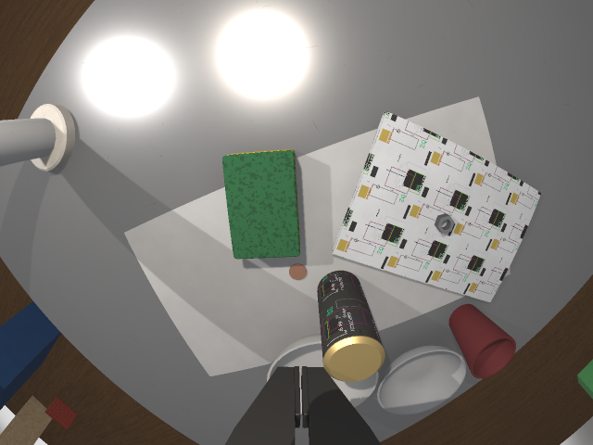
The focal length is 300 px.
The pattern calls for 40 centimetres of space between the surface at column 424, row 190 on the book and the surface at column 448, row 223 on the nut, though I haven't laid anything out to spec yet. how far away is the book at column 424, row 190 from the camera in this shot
31.3 centimetres
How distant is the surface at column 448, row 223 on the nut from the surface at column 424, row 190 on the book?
5 centimetres
